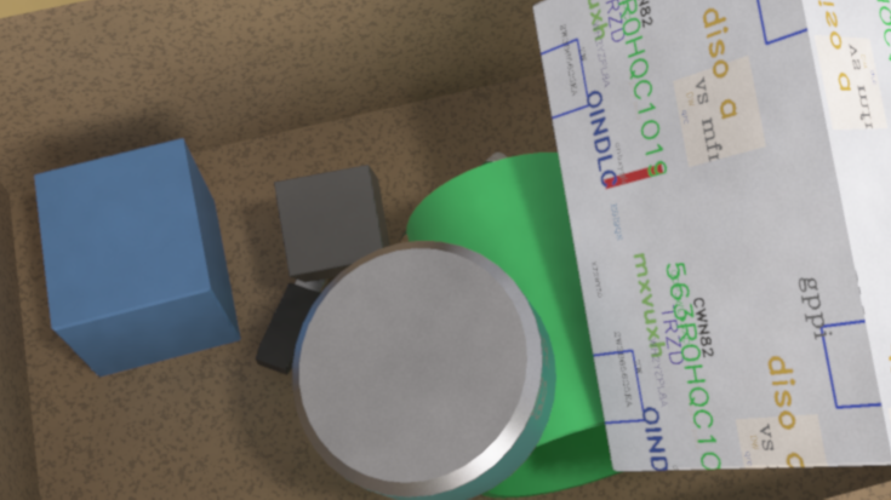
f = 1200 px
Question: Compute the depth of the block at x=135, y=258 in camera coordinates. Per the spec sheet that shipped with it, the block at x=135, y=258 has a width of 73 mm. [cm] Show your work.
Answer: Physical size = 7.3 cm, as given
Opposite edges: (46, 280), (220, 237)
Size in the image = sqrt((220 - 46)^2 + (280 - 237)^2) = 179 px
Depth = focal length * physical size / size in the image = 1200 * 7.3 / 179 = 48.9 cm
